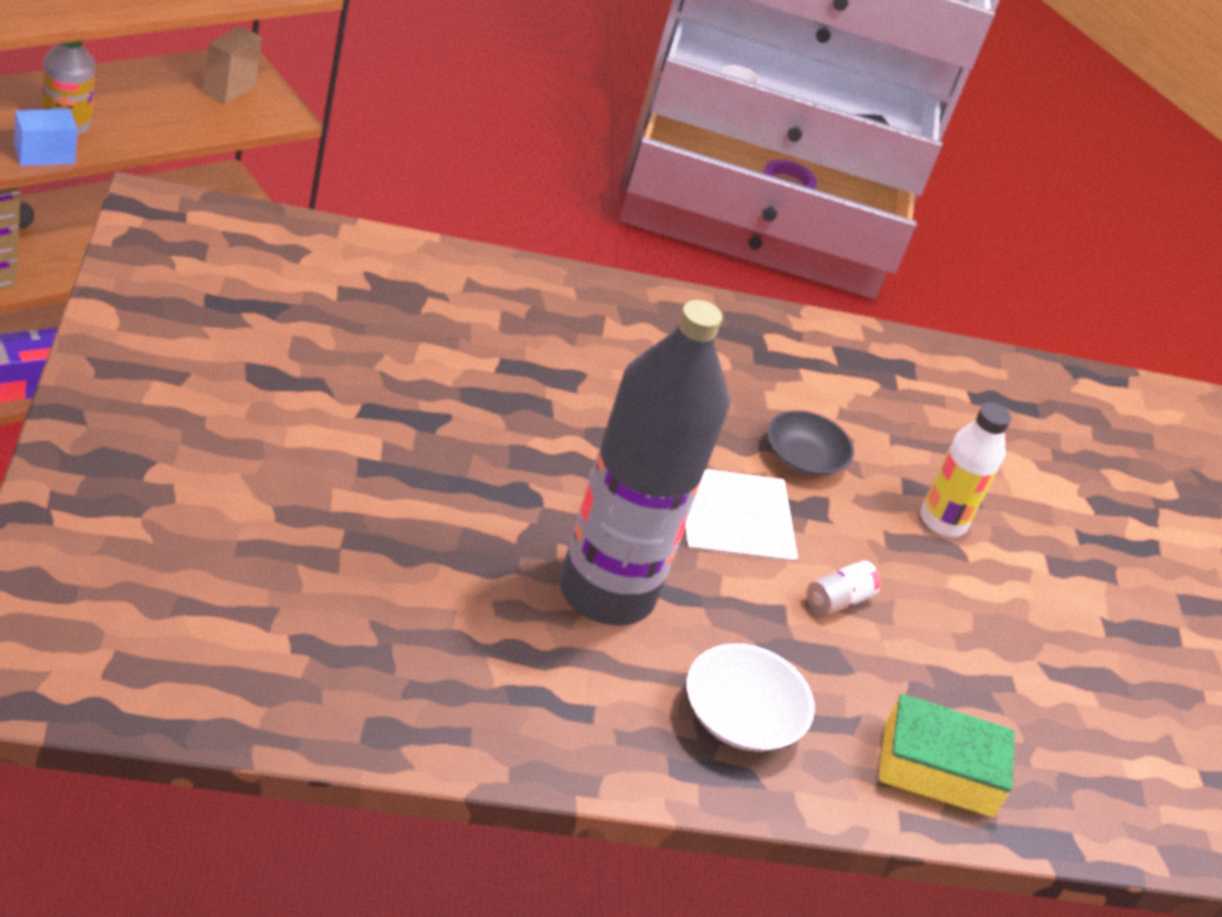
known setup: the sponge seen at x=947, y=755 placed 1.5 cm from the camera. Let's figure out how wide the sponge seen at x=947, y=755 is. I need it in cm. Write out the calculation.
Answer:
1.5 cm can't be right, so I'll go by the picture.
Depth ≈ 153.6 cm
Endpoints: (935, 798), (962, 713)
Size in pixels = √((962 − 935)² + (798 − 713)²) = 89 px
Focal length ≈ 1860 px
Actual size = depth × size in pixels / focal length = 153.6 × 89 / 1860 = 7.3 cm
